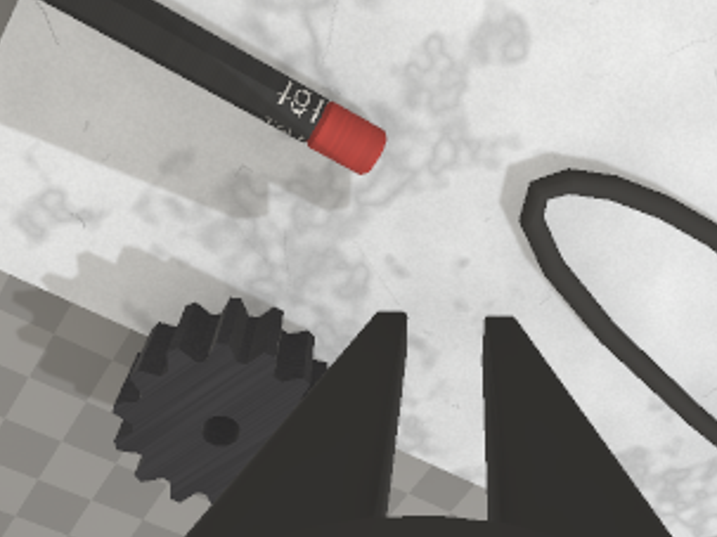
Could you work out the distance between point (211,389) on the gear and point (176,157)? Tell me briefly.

~48 mm

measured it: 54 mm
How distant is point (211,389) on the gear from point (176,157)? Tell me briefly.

Using the given value, 54 mm.

